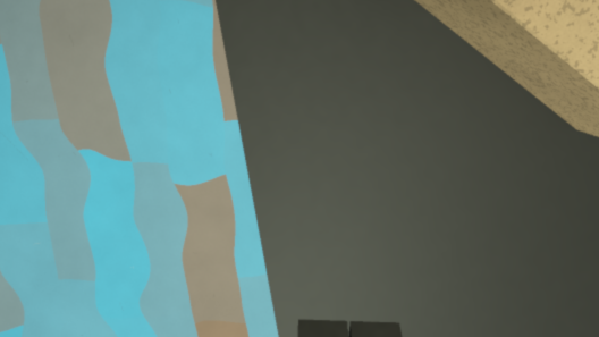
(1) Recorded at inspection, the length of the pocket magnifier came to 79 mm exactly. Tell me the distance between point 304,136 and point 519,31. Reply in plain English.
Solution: The 3D distance between point 304,136 and point 519,31 comes to 115 mm.
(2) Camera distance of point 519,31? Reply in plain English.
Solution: Measured from the camera, point 519,31 is 149 mm away.
